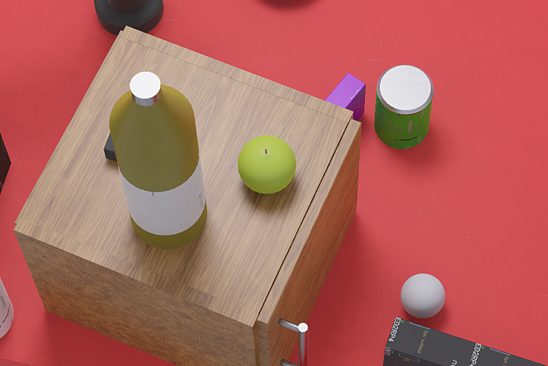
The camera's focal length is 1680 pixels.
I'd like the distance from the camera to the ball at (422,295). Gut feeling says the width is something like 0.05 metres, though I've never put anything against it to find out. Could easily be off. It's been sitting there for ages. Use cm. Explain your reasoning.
True size ~ 5.5 cm
Edges: (401, 295), (444, 295)
Apparent size = 444 - 401 = 43 px
Distance from the camera = focal length * true size / apparent size = 1680 * 5.5 / 43 = 214.9 cm
